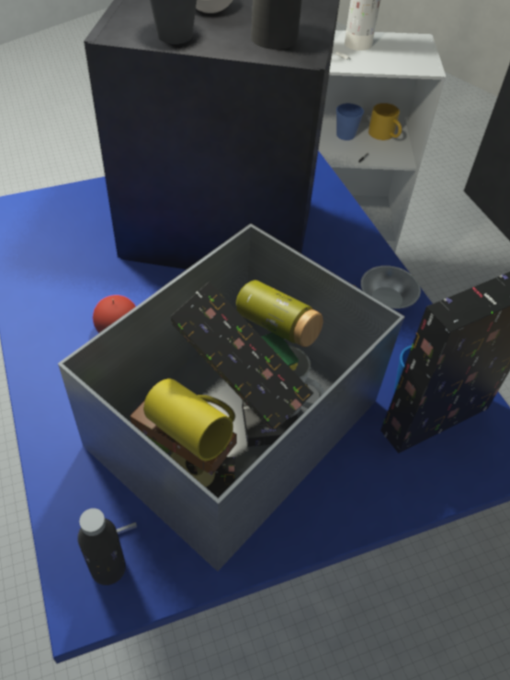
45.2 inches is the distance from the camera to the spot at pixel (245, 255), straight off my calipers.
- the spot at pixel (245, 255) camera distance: 45.2 inches.
